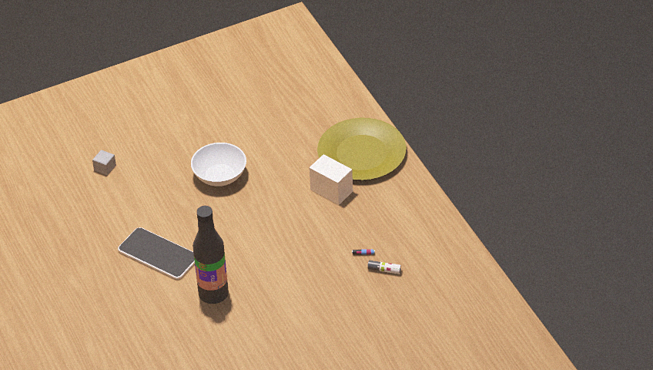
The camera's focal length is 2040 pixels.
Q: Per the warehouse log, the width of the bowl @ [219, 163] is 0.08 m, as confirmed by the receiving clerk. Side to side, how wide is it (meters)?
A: 0.08 m wide.
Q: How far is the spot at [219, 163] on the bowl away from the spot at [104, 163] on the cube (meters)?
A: I get 0.17 m.
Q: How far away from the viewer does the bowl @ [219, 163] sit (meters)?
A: Depth: 3.06 m.
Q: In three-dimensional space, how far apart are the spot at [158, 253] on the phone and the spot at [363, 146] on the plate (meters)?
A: Straight line: 0.36 m.
